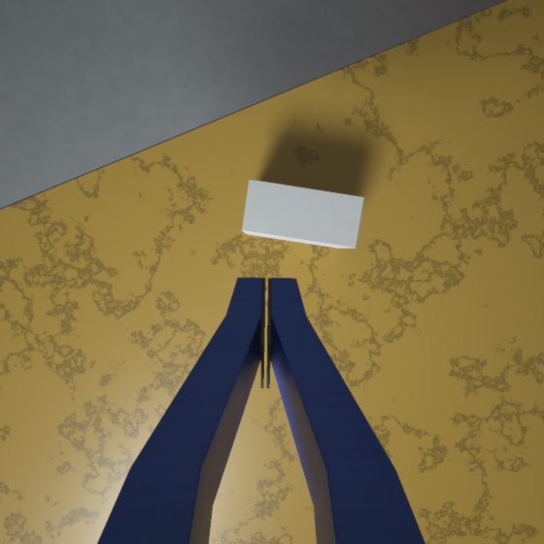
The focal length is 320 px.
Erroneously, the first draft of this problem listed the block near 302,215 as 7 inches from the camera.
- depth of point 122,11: 42.4 inches
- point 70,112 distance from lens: 43.2 inches
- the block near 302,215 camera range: 8.8 inches
